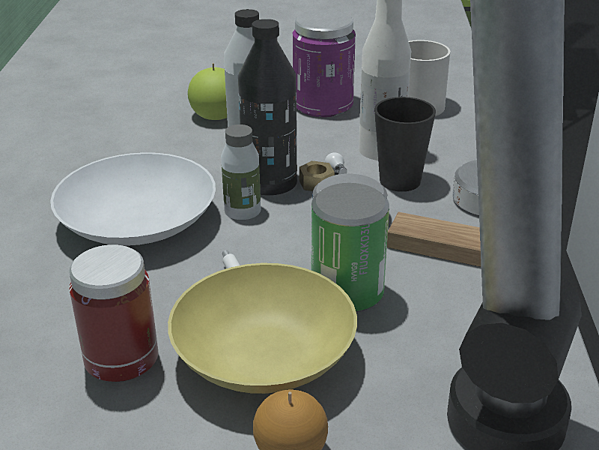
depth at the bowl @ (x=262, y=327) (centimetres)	81
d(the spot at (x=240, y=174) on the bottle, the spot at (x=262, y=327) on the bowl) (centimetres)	21
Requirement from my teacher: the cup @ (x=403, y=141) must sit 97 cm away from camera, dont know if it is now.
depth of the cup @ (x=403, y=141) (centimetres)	98
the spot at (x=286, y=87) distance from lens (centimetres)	96
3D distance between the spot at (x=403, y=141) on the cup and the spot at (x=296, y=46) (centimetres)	26
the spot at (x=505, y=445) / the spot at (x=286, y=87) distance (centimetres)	47
